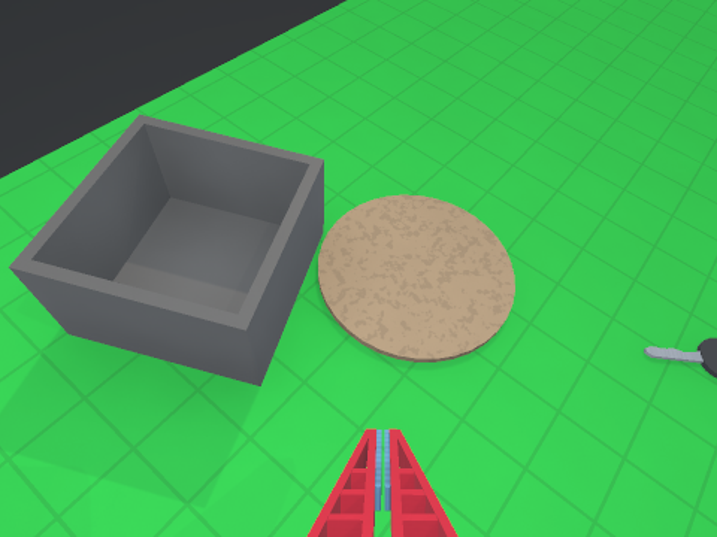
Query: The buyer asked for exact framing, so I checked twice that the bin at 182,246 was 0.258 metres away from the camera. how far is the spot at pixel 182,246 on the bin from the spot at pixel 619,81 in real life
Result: Around 0.346 metres.
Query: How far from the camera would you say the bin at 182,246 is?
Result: 0.258 metres.
